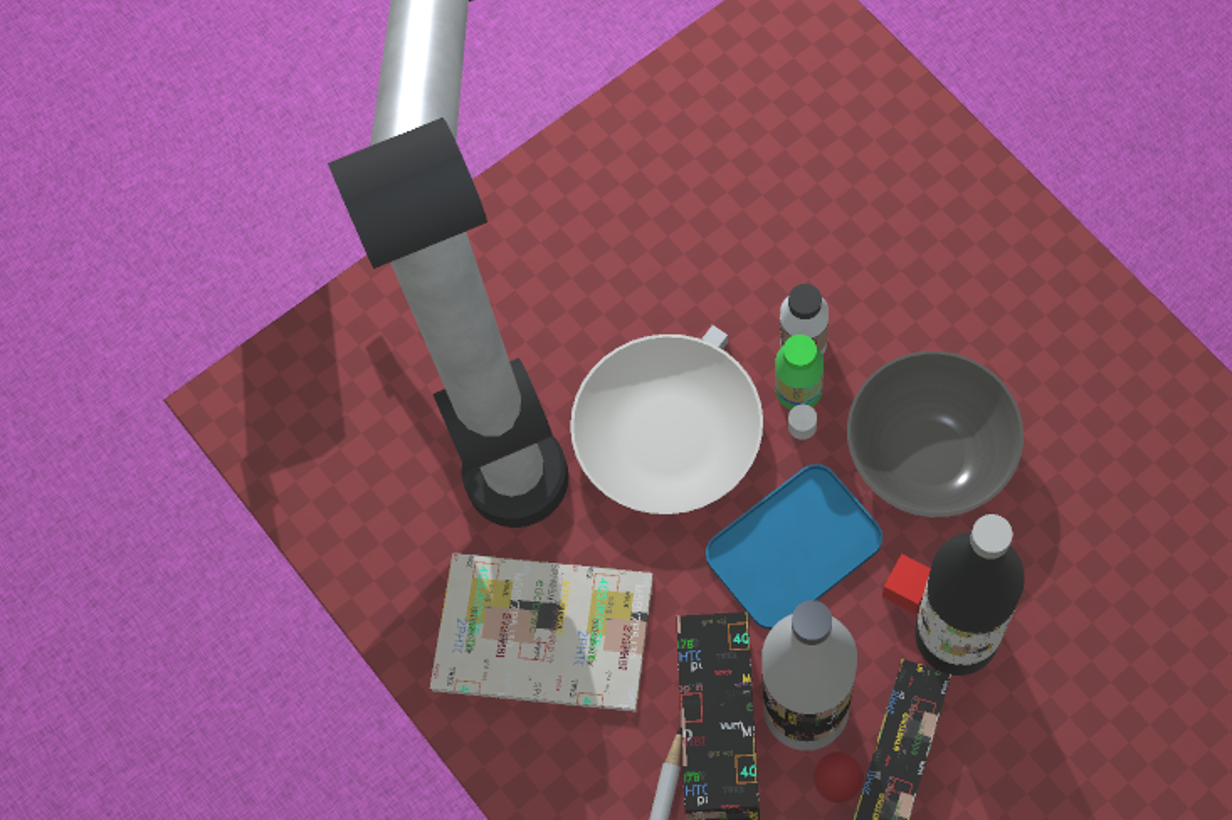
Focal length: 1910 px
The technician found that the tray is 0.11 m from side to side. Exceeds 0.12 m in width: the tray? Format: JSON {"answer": false}
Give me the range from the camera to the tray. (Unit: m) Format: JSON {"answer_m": 1.34}
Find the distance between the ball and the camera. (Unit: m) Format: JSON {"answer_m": 1.25}
